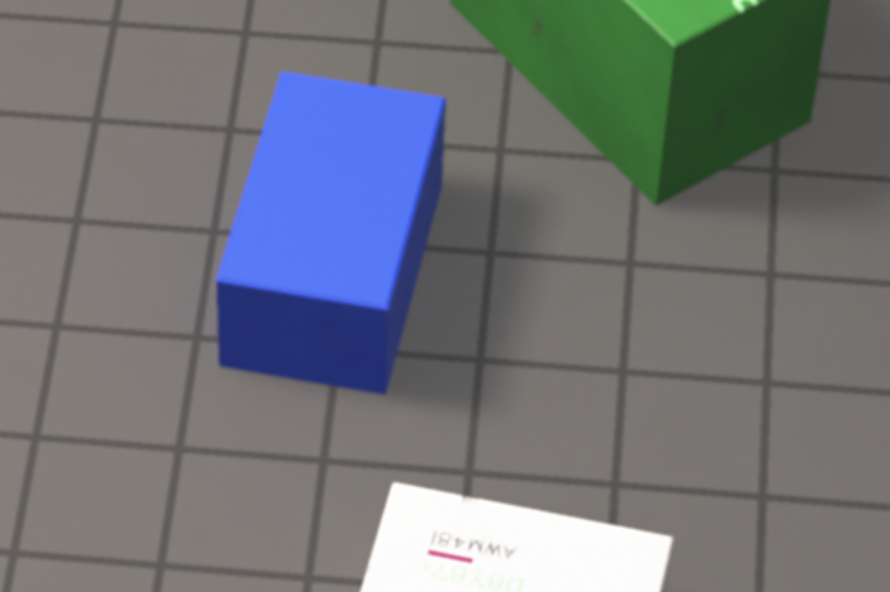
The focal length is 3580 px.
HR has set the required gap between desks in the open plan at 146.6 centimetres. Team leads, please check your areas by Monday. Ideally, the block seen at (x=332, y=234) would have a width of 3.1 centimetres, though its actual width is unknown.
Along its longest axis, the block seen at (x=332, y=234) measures 9.8 centimetres.
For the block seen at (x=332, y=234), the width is 5.9 centimetres.
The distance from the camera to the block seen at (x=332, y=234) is 109.4 centimetres.
